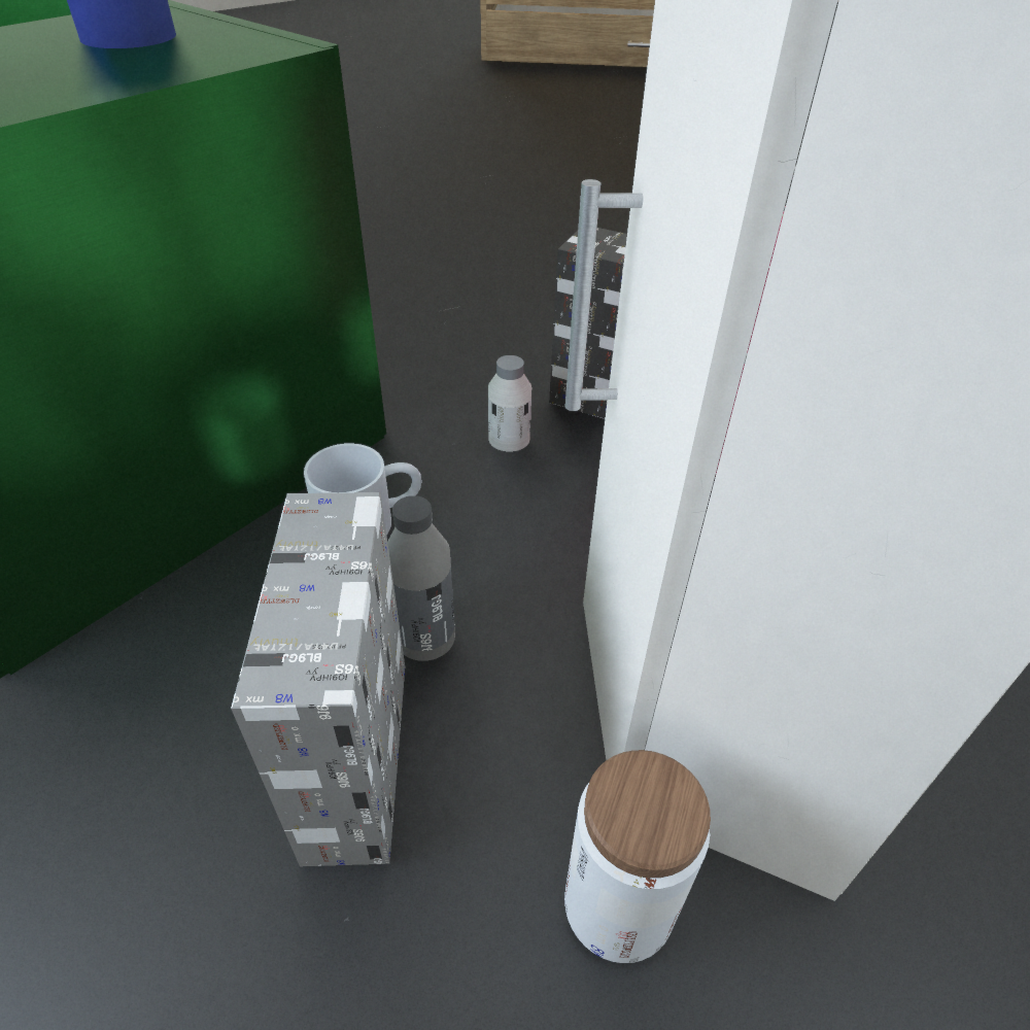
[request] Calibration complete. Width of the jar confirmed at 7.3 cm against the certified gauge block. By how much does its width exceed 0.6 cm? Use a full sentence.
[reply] That would be 6.7 cm.
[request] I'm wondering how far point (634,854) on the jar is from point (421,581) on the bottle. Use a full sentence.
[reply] The vector from point (421,581) on the bottle to point (634,854) on the jar has a length of 27.7 cm.
